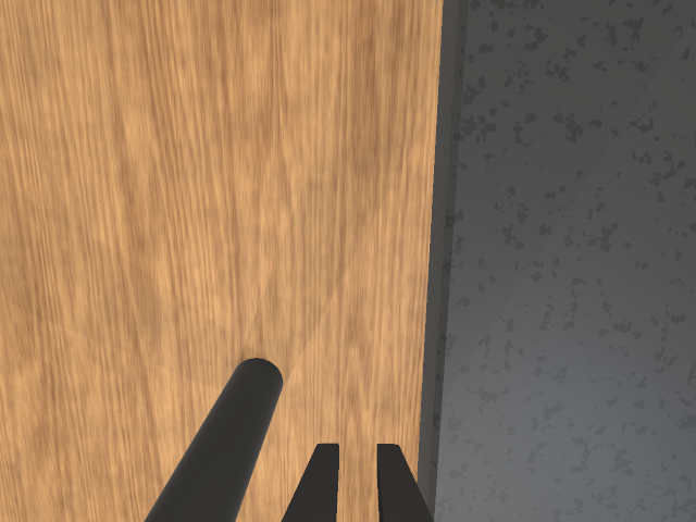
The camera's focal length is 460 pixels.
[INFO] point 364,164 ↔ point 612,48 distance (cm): 62.3
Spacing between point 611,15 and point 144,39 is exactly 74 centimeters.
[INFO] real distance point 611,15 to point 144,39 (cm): 74
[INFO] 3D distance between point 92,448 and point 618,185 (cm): 98.6
